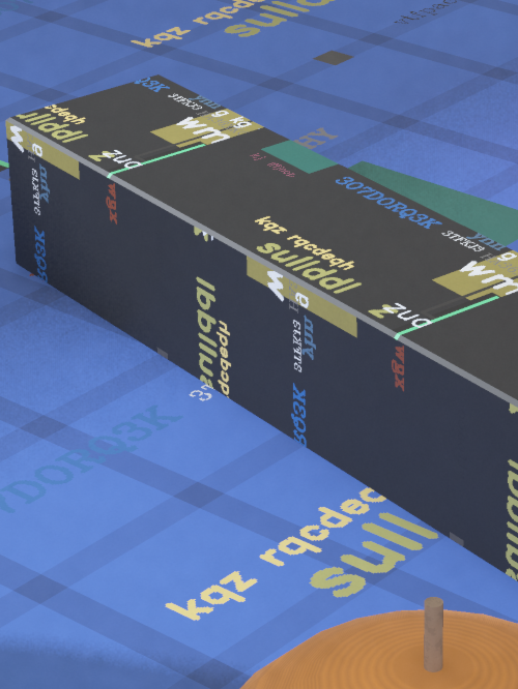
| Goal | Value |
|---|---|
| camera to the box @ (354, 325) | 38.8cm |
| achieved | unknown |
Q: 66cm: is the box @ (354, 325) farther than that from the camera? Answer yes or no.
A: No.
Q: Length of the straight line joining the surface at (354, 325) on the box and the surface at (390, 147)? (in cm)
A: 17.4cm.
